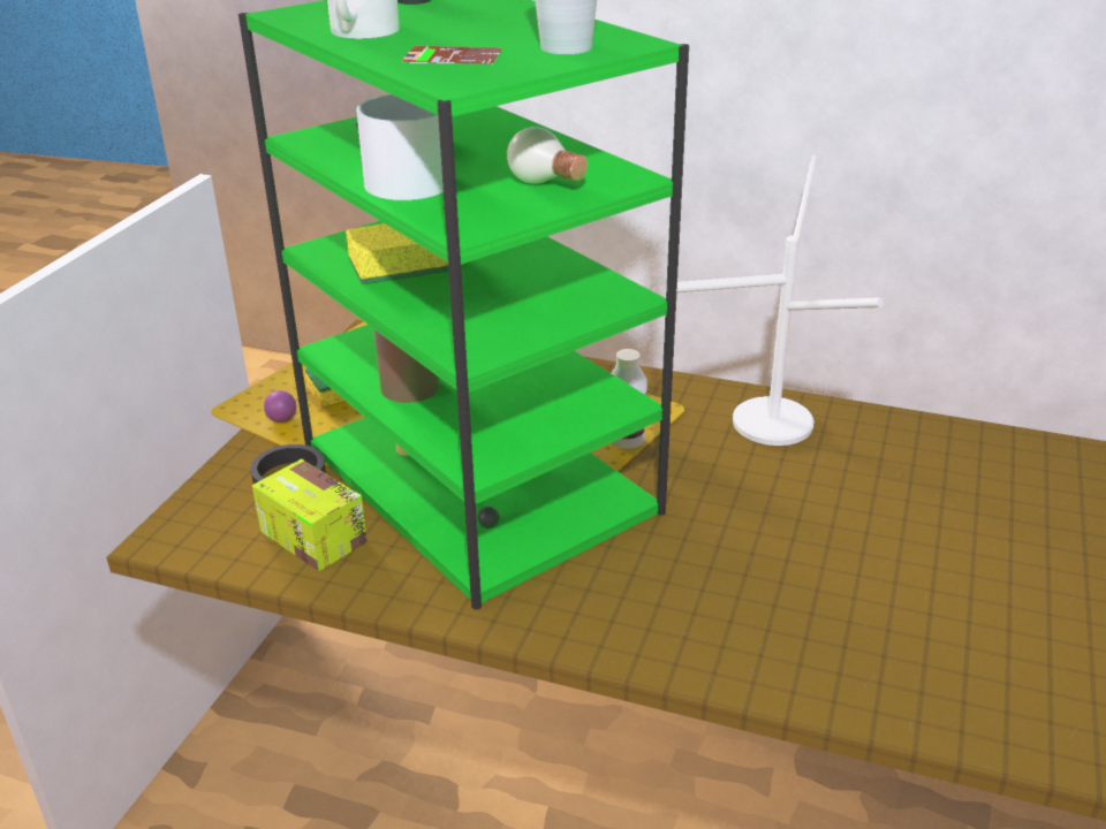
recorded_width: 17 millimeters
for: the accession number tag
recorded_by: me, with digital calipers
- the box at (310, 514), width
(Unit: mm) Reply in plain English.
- It's about 96 millimeters across.
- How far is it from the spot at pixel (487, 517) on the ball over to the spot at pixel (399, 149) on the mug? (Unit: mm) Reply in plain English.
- Looks like 446 millimeters.
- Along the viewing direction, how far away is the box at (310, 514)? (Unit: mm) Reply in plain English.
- About 1292 millimeters.
